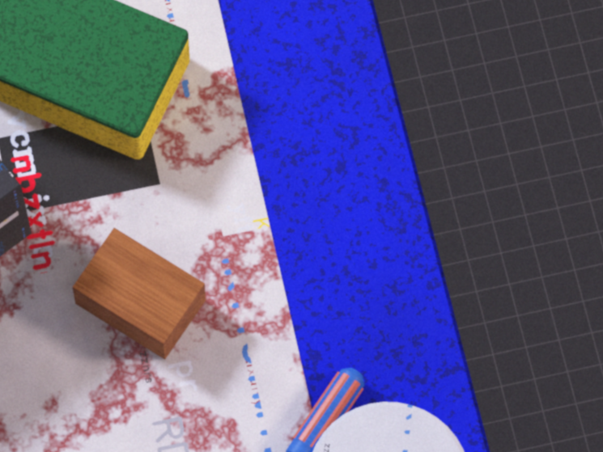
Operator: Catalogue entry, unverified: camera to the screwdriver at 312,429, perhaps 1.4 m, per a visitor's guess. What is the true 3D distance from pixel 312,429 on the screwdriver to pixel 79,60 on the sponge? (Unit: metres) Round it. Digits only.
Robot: 0.2
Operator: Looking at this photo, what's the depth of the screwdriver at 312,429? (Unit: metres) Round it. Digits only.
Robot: 1.6
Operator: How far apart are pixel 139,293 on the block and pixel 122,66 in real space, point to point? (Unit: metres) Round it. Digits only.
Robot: 0.1
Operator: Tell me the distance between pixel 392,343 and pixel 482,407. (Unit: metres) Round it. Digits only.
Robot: 0.9
